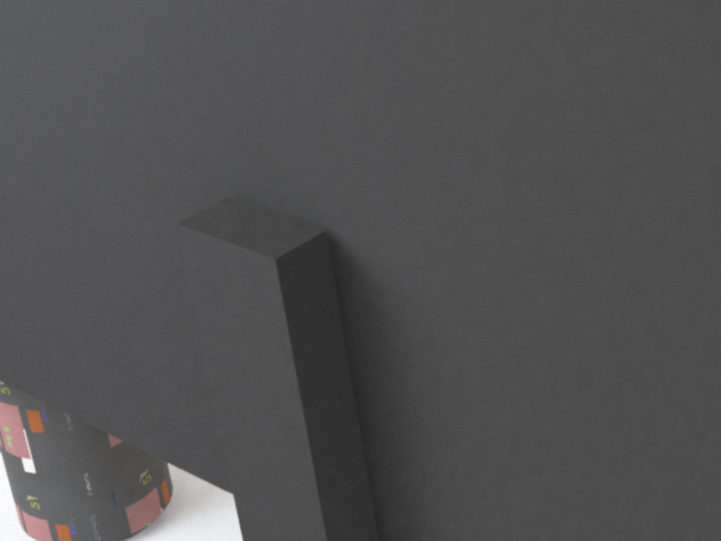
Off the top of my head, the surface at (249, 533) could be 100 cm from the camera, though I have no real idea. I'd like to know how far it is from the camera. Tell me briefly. Close to 85 cm.
